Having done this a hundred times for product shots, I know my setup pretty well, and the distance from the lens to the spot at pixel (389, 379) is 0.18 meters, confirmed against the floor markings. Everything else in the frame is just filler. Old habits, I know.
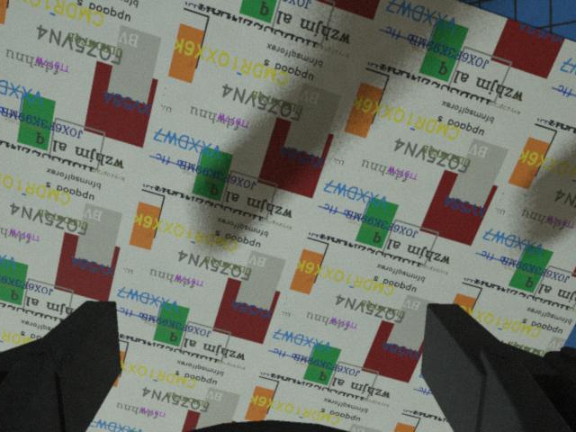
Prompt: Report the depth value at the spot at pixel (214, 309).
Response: Around 0.169 meters.

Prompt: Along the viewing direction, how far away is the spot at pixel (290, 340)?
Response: Around 0.174 meters.

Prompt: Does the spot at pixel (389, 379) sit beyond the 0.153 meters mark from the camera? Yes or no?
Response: Yes.

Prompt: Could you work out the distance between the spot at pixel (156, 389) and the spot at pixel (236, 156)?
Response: Around 0.098 meters.

